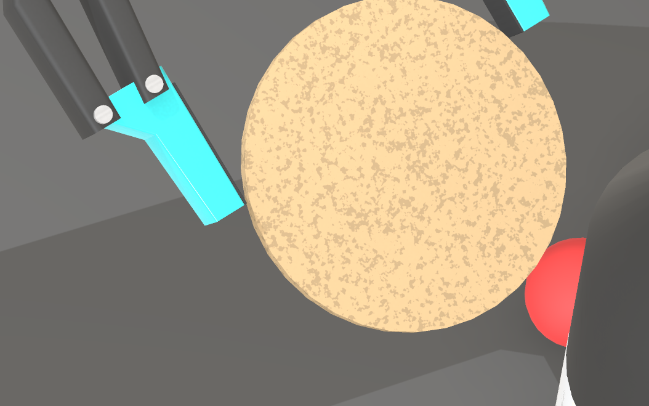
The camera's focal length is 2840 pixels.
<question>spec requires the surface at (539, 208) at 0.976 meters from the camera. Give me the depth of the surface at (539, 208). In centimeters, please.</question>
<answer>Roughly 73.6 cm.</answer>
